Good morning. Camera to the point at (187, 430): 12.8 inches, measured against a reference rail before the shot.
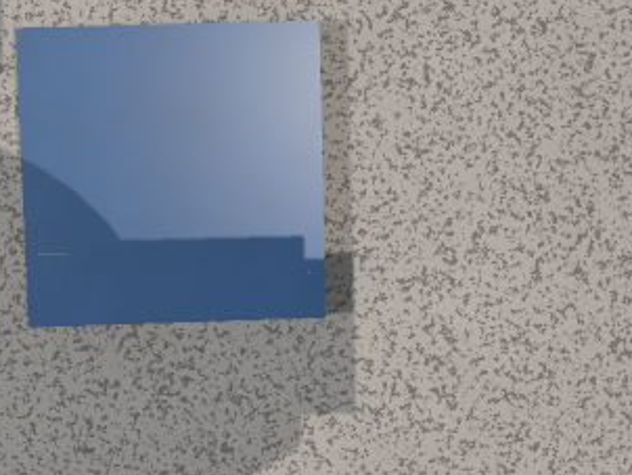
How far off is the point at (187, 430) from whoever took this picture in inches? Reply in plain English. The depth is 12.8 inches.
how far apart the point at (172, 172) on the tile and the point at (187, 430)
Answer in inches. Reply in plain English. It comes to 2.7 inches.
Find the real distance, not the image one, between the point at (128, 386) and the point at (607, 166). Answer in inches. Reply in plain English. Straight line: 5.4 inches.
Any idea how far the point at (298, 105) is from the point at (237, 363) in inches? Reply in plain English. I get 2.7 inches.
